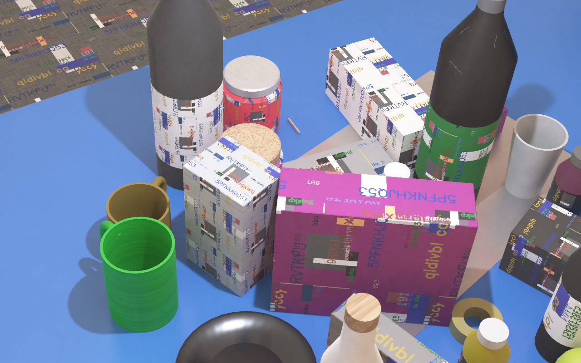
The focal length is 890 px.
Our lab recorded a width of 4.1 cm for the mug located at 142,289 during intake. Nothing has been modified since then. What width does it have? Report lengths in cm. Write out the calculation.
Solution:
Real size: about 4.1 cm, as given
There's nothing to calculate: the width is 4.1 cm.
